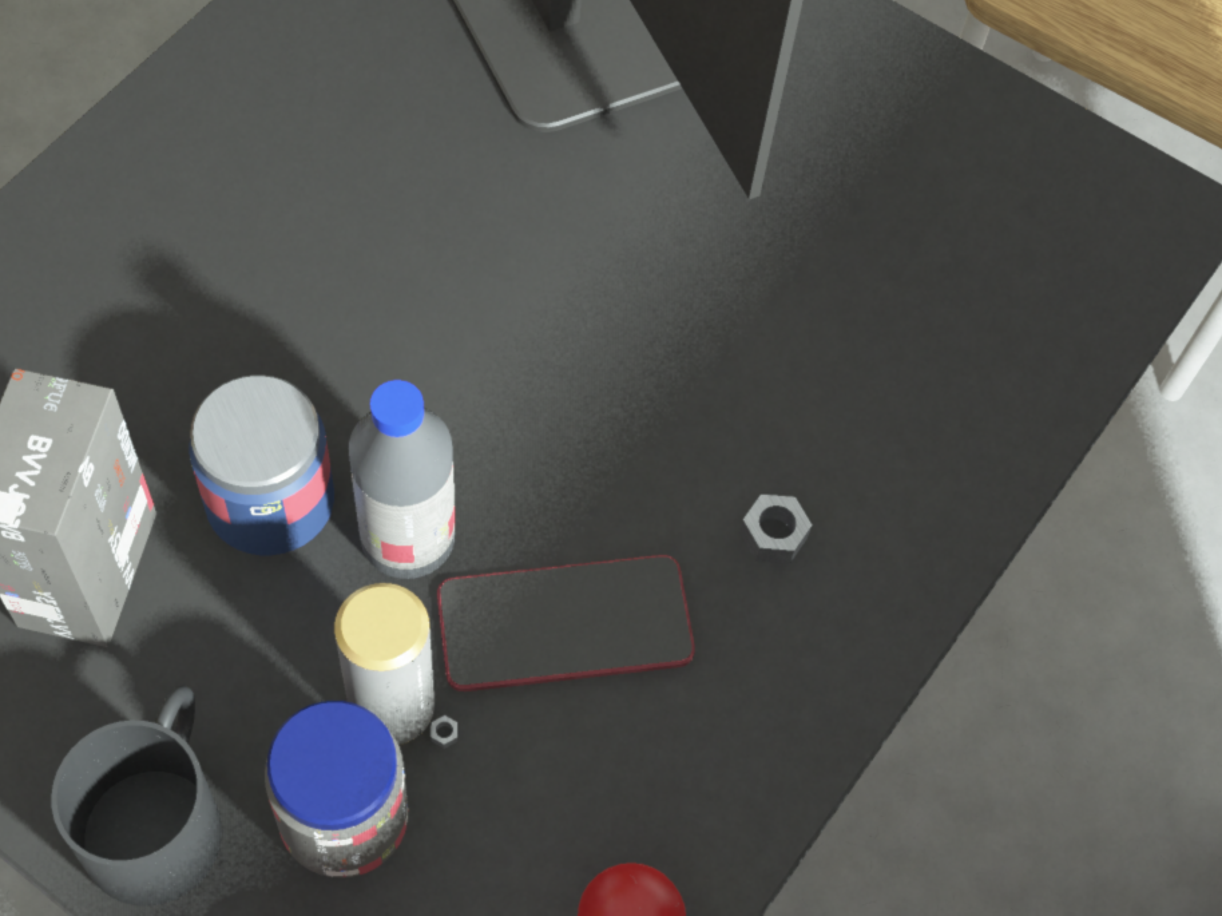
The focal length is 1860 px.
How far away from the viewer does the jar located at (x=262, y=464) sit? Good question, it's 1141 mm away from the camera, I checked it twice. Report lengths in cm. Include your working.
Depth = 114.1 cm, as given
There's nothing to calculate: the depth is 114.1 cm.
